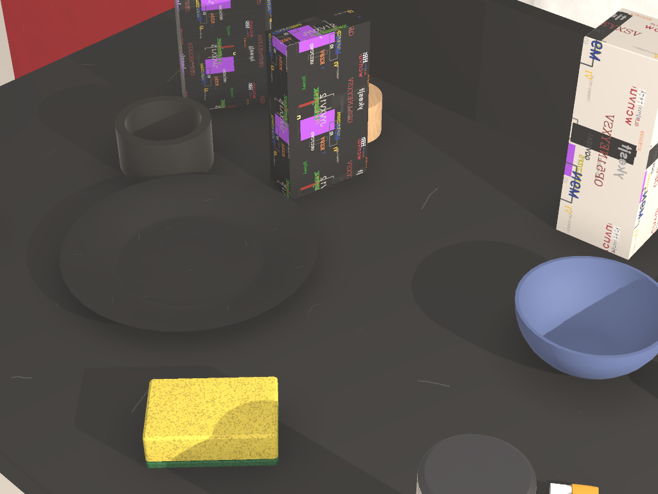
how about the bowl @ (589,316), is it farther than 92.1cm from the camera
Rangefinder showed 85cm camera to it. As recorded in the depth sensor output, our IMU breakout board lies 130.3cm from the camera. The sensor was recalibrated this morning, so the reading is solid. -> no
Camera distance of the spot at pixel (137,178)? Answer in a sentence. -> The spot at pixel (137,178) has a depth from the camera of 98.9cm.
